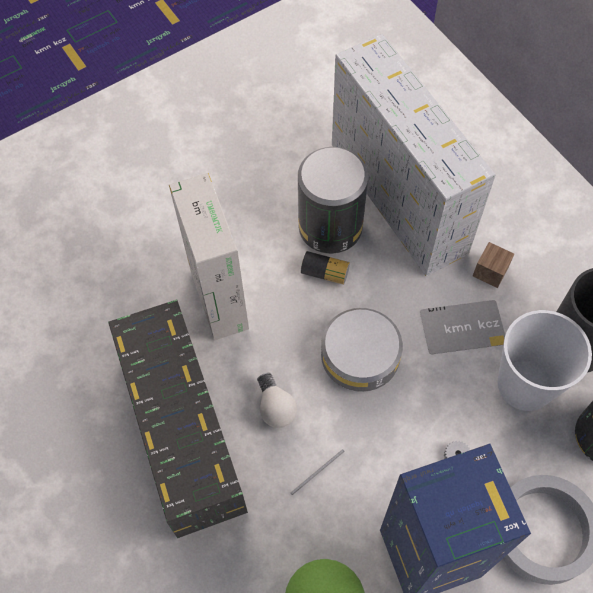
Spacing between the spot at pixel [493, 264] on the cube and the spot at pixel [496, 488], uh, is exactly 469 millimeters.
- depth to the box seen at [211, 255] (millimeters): 1075
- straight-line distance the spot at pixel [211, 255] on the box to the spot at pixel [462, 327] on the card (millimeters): 420
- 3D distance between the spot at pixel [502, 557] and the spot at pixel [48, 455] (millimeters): 623
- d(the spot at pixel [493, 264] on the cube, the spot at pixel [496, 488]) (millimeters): 469
